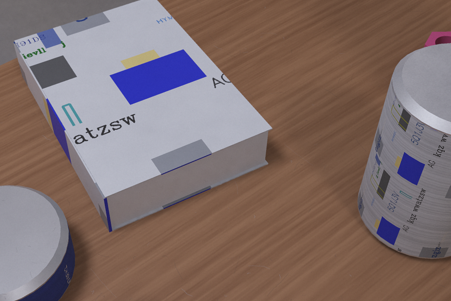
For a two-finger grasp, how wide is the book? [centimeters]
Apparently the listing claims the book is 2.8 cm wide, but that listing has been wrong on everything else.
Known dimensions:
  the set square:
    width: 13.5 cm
I'd estimate 12.4 cm.
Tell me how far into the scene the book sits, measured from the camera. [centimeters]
About 43.6 cm.
